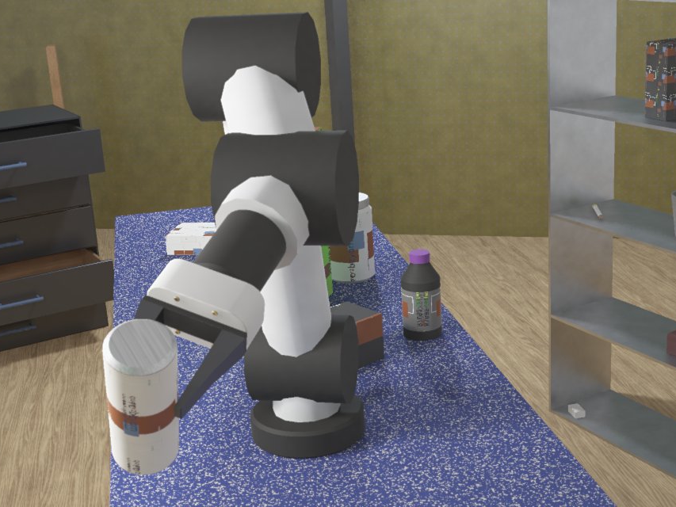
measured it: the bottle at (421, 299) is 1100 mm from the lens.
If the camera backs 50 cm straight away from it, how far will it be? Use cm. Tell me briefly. That comes to 160 cm.
